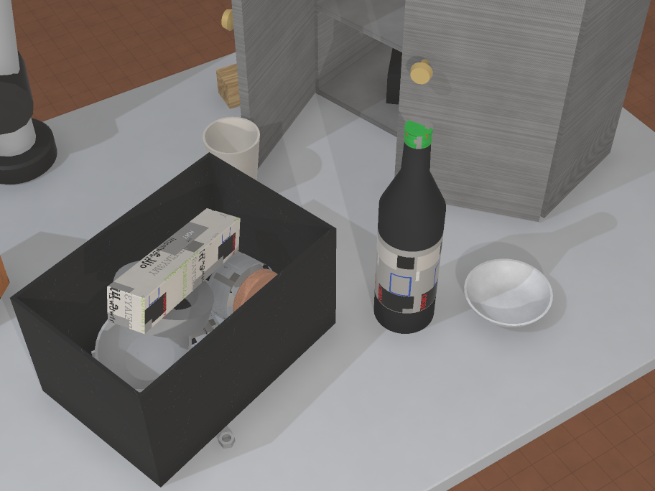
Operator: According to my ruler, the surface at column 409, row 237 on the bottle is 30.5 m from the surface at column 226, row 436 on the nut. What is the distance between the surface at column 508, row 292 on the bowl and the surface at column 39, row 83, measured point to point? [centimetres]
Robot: Around 202.1 centimeters.
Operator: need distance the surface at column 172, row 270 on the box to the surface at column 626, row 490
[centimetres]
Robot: About 132.7 centimeters apart.
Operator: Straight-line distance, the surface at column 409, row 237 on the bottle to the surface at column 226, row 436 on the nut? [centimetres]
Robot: 30.5 m can't be right. It looks like about 30.5 centimeters.
